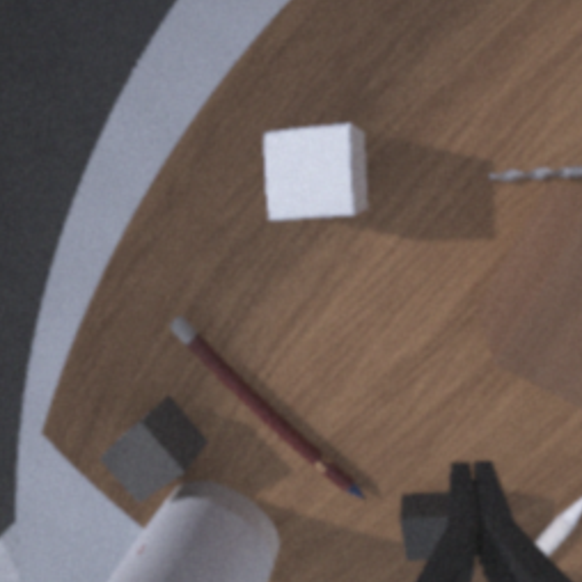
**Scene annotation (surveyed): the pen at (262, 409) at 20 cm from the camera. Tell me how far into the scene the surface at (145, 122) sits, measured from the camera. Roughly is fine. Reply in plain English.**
The camera is 19 cm from the surface at (145, 122).

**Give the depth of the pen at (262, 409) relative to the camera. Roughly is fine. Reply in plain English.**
I'll go with the given 20 cm.

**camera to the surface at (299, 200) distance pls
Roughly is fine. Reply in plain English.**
That's 15 cm.

